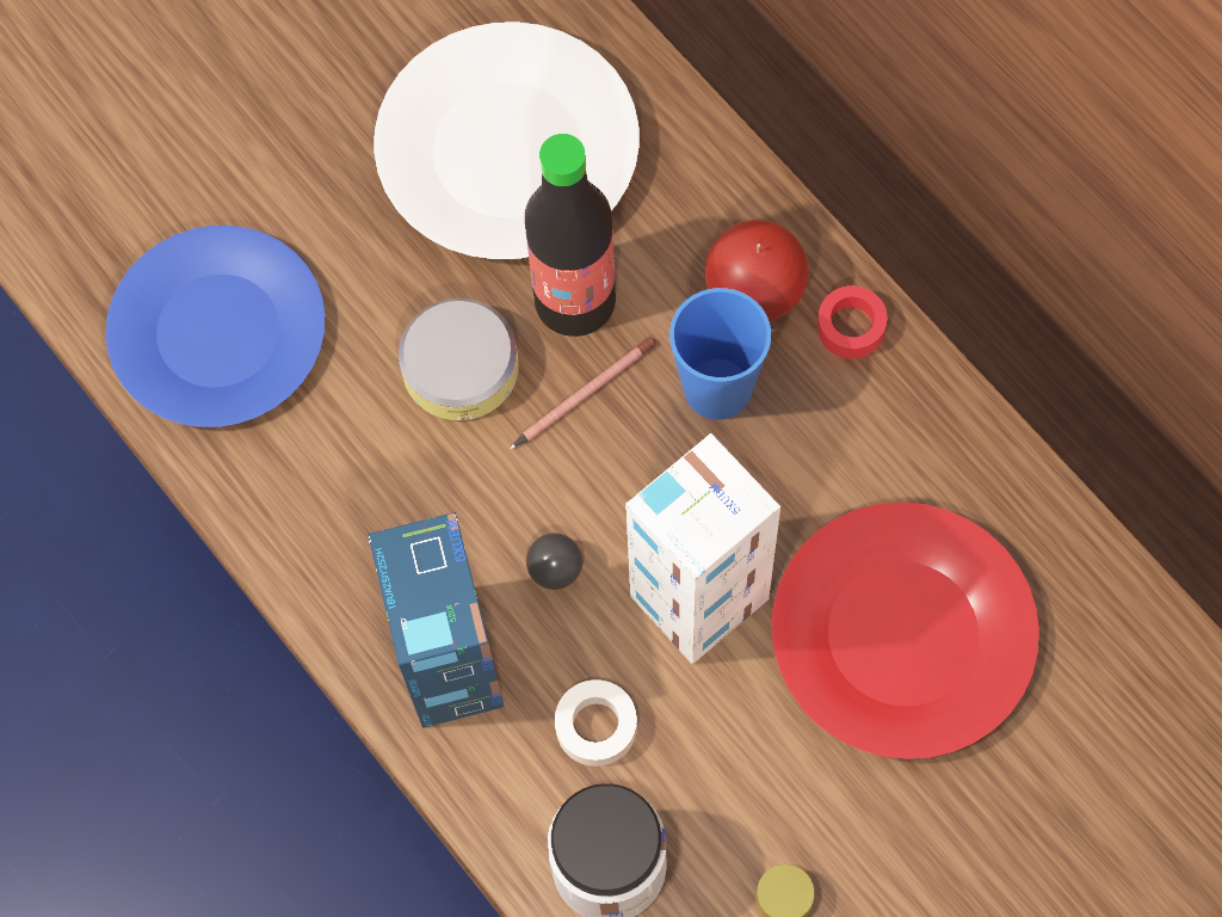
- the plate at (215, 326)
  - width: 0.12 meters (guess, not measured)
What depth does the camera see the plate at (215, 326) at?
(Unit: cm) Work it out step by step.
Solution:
True size: about 15.9 cm
Edge pixels: (106, 326), (323, 326)
Size in the image = 323 - 106 = 217 px
Focal length: about 2470 px
Distance = focal length * true size / size in the image = 2470 * 15.9 / 217 = 181.0 cm
